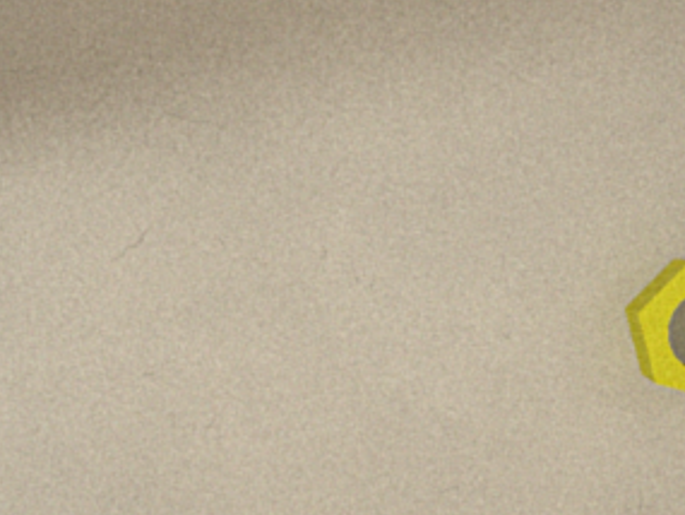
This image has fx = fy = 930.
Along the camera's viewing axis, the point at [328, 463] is 302 mm out.
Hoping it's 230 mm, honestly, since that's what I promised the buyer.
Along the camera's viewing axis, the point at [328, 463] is 302 mm out.
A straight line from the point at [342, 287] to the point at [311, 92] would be 62 mm long.
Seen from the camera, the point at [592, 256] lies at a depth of 292 mm.
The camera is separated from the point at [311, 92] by 300 mm.
